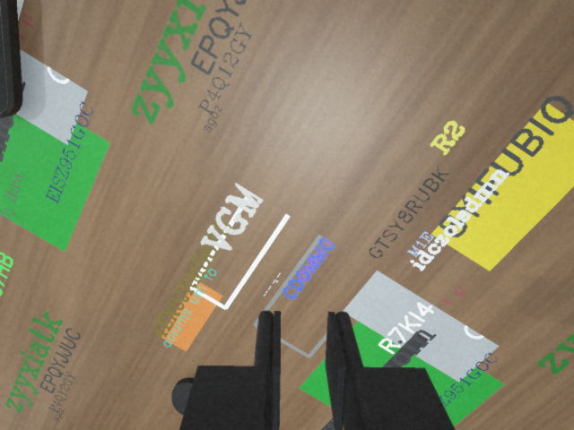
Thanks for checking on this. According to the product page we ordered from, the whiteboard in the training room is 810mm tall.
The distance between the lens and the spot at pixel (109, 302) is 214mm.
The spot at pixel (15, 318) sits 228mm from the camera.
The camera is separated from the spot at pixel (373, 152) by 166mm.
